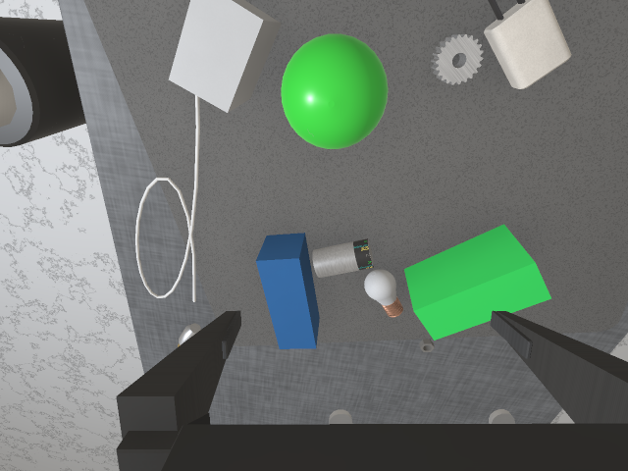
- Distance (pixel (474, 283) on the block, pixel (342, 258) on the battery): 10.3 cm
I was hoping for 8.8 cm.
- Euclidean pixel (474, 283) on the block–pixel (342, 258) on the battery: 10.3 cm
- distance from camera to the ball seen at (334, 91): 18.1 cm
